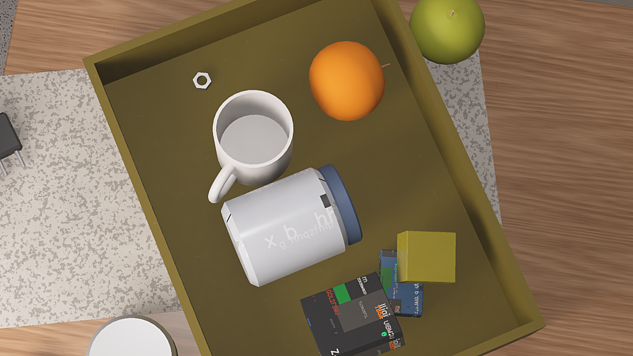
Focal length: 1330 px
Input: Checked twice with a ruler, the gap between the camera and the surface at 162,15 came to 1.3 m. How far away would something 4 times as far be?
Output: 5.2 m
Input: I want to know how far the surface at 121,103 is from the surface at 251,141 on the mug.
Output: about 0.13 m
